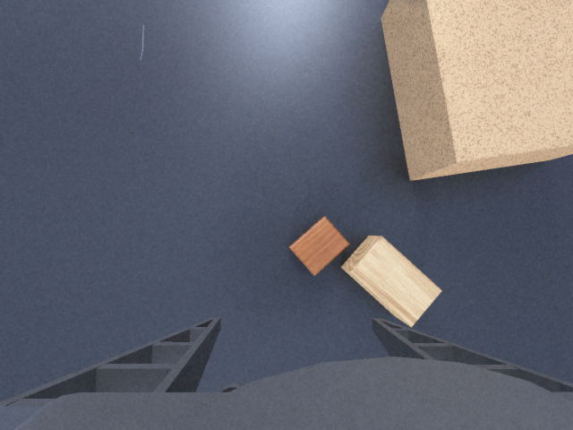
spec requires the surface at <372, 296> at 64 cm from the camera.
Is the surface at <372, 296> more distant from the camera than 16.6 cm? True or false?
true
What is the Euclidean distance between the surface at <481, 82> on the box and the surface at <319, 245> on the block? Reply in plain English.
The segment joining the surface at <481, 82> on the box and the surface at <319, 245> on the block has a length of 14 cm.
